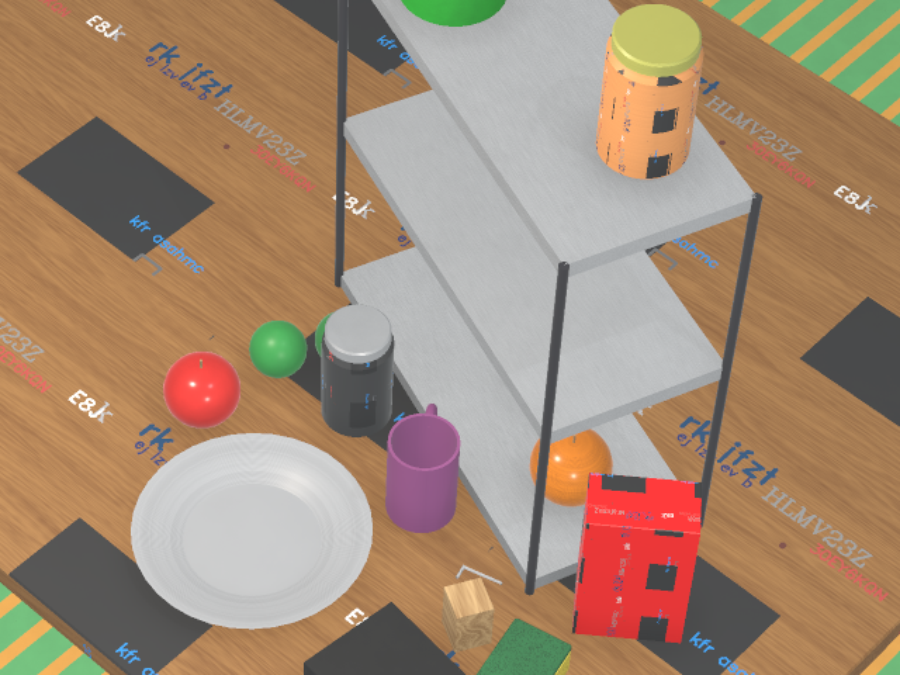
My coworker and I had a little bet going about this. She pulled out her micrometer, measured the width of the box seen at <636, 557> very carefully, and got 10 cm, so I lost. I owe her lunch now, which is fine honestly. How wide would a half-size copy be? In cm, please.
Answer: 5
